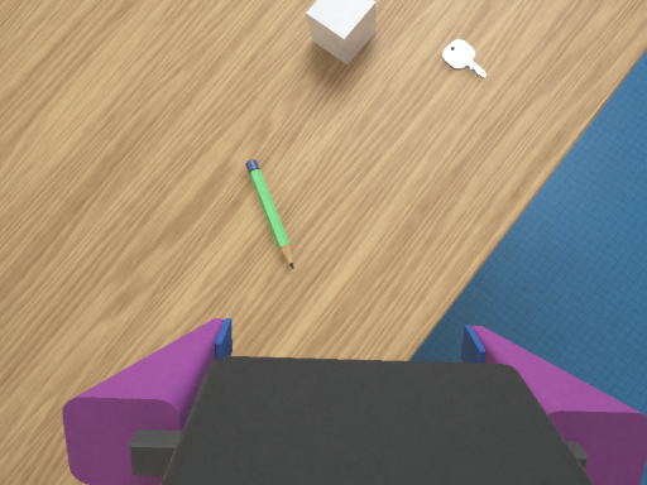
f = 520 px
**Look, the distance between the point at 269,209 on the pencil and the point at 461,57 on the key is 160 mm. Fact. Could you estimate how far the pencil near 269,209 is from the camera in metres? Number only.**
0.328

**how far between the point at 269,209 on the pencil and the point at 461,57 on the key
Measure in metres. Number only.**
0.16

